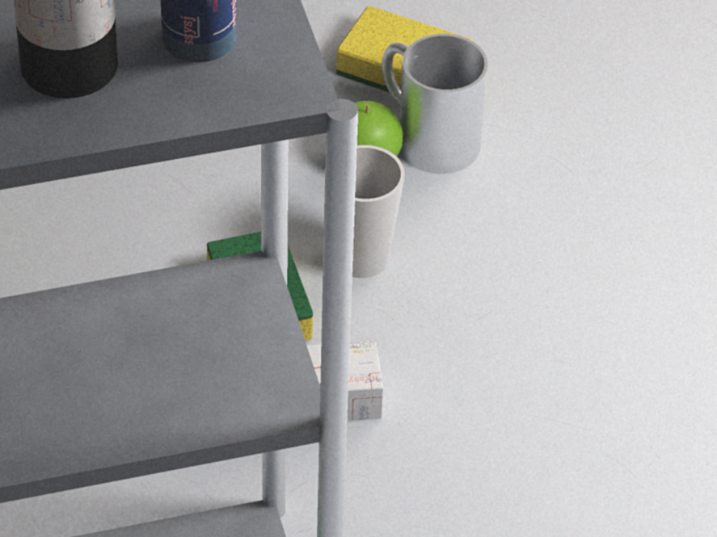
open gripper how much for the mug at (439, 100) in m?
0.08 m.

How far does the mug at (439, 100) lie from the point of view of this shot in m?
2.3 m.

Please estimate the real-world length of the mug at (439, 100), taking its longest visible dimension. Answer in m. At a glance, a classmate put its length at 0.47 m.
0.13 m.

